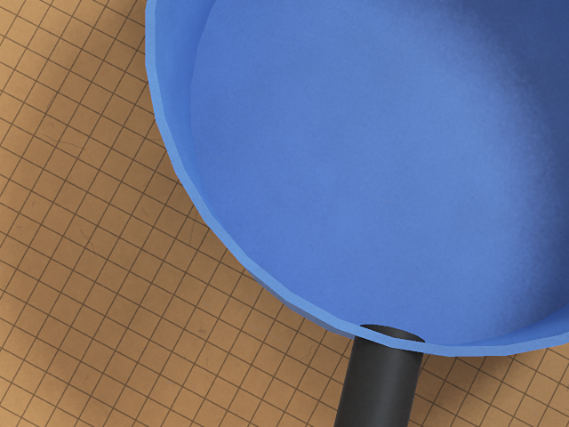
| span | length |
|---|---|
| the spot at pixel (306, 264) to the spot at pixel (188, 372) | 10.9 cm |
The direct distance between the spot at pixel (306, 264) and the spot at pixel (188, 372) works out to 10.9 cm.
